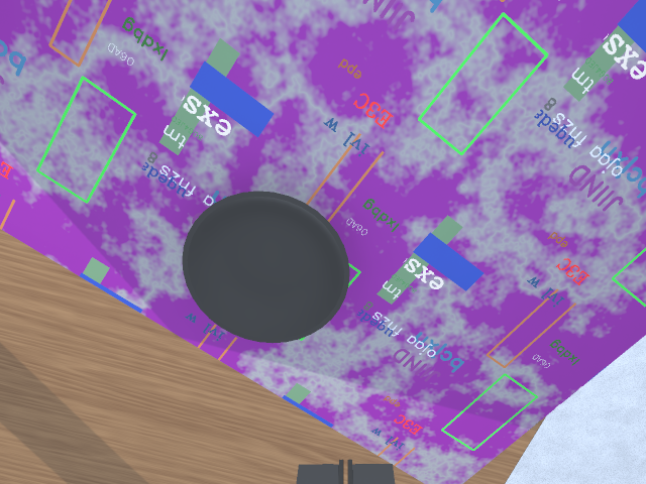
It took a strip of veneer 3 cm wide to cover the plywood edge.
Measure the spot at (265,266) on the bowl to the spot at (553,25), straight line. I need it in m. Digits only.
0.196
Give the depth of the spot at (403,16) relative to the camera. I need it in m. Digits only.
0.207
